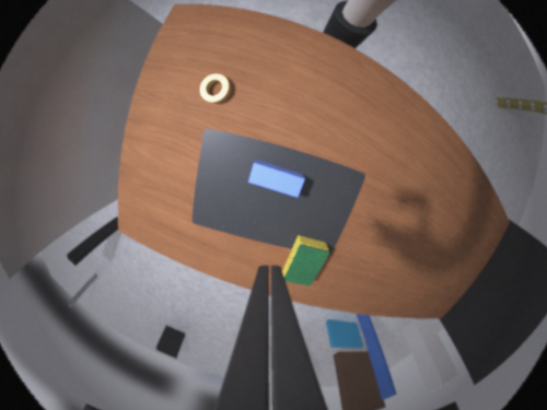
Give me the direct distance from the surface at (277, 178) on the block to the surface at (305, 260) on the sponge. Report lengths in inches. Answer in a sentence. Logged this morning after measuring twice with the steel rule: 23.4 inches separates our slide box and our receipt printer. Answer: The surface at (277, 178) on the block and the surface at (305, 260) on the sponge are 7.2 inches apart.
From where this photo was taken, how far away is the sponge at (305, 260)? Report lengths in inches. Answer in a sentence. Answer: The distance from the camera to the sponge at (305, 260) is 14.9 inches.
